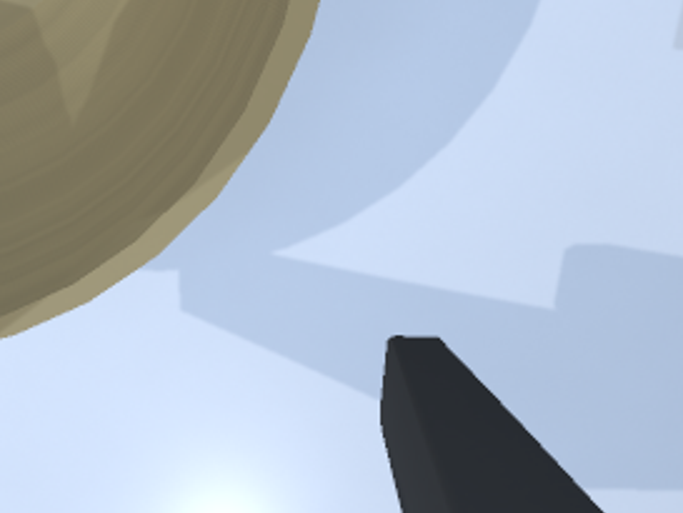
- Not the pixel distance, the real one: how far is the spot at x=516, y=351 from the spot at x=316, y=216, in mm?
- 46 mm.
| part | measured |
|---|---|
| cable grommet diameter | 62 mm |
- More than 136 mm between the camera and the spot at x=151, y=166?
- Nope.
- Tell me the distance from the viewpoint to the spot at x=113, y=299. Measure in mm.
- 145 mm.
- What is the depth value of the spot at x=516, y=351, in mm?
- 159 mm.
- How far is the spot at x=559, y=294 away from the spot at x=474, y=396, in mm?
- 66 mm.
